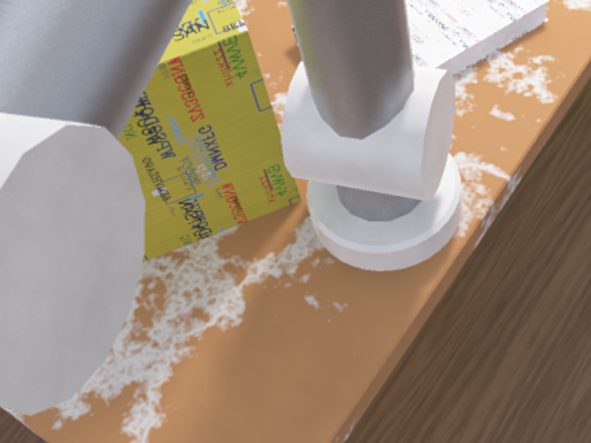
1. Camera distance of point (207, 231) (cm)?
75.9 centimetres.
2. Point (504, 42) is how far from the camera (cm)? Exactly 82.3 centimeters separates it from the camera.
82.3 centimetres.
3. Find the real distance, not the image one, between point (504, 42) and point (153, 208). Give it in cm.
36.2 centimetres.
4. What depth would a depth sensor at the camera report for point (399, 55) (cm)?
56.8 centimetres.
